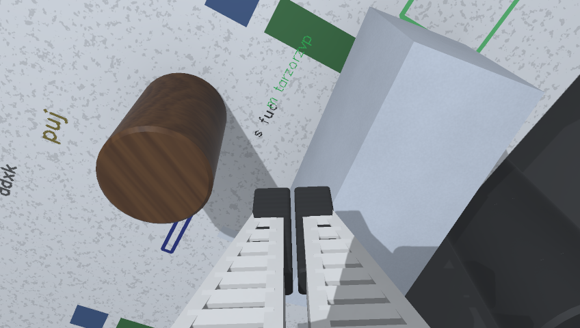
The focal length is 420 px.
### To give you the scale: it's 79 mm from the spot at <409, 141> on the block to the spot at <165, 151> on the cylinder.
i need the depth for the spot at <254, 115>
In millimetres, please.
193

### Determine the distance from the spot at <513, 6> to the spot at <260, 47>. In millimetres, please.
107

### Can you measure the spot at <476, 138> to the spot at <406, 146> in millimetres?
23

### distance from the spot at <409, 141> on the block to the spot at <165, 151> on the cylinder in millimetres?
79

